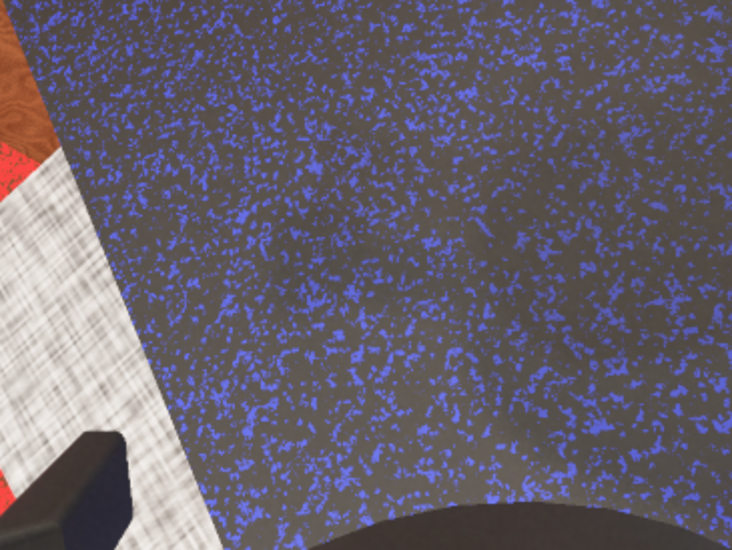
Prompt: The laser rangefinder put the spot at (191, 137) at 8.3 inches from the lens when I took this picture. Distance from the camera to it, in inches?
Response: No need to estimate: it's 8.3 inches.

